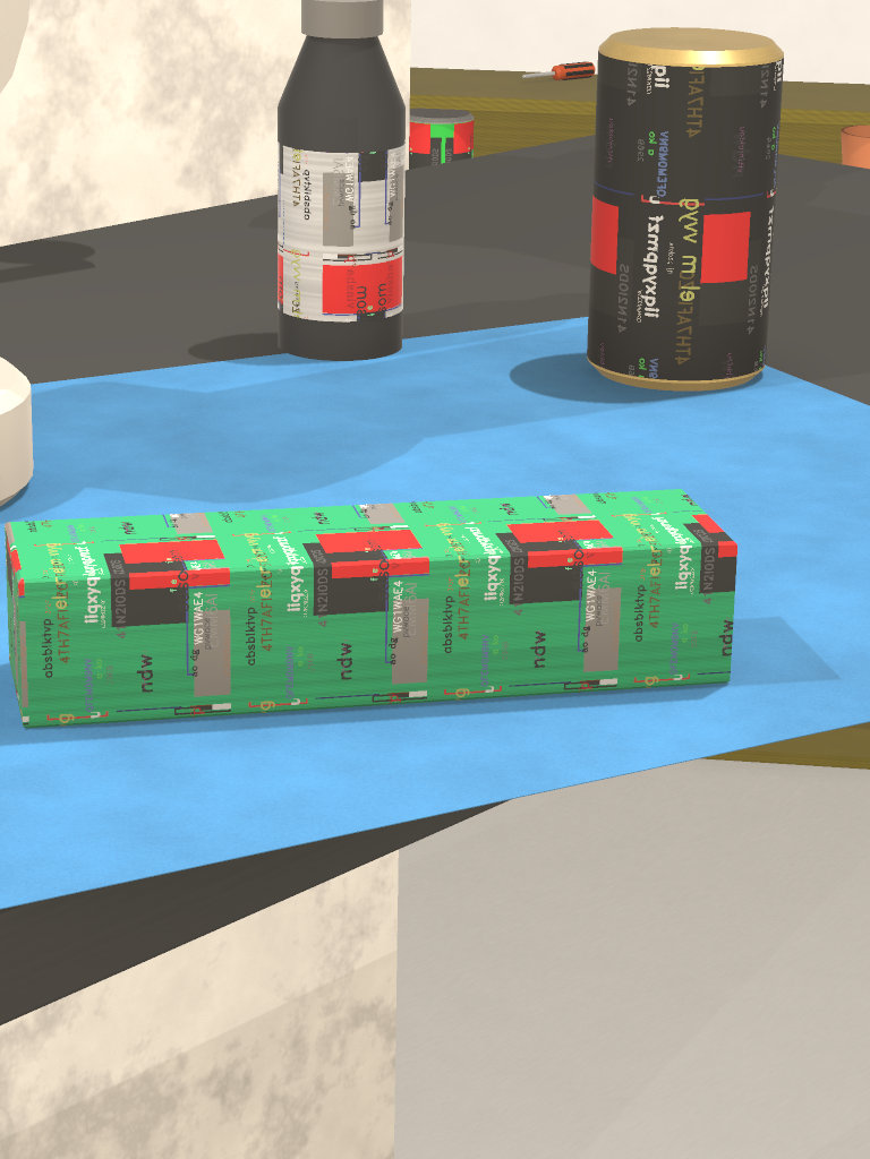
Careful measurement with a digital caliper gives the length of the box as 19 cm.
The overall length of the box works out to 19 cm.
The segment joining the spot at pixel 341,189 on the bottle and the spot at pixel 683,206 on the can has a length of 13 cm.
